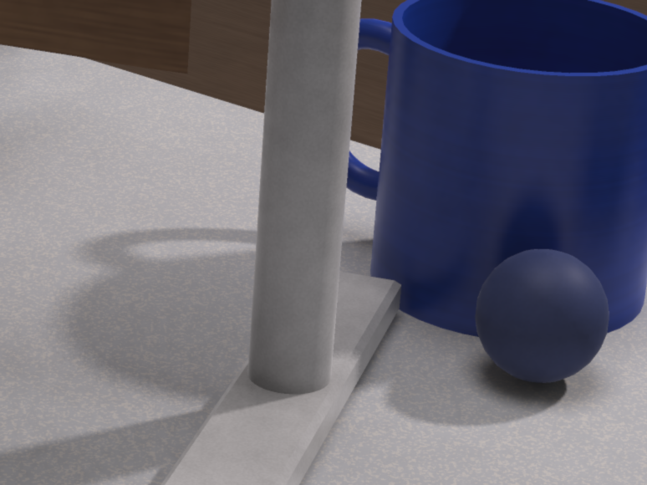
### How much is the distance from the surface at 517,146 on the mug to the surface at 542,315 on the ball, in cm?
Approximately 5.6 cm.

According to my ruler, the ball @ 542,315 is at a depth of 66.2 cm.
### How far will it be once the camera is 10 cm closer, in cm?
56.2 cm.

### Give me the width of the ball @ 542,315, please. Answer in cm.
Approximately 3.9 cm.

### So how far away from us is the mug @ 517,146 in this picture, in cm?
Approximately 68.5 cm.

